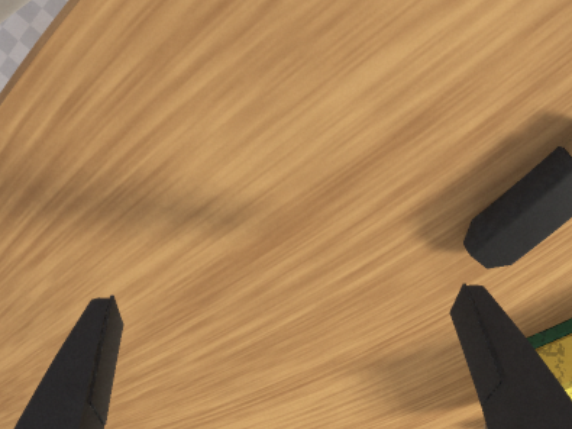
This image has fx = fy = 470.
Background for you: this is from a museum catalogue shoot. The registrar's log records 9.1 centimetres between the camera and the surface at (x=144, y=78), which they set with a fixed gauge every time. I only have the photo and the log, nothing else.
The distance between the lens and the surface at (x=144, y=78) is 9.1 centimetres.
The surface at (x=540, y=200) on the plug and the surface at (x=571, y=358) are 8.9 centimetres apart.
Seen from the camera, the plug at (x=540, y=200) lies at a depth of 10.9 centimetres.
